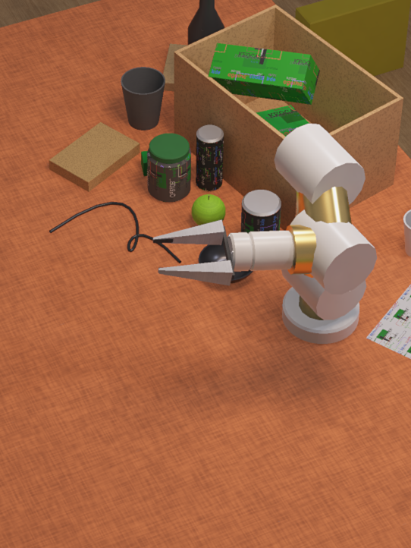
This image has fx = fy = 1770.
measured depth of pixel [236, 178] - 11.4 ft
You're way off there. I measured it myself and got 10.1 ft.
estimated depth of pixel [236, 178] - 10.1 ft
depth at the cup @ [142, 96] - 10.3 ft
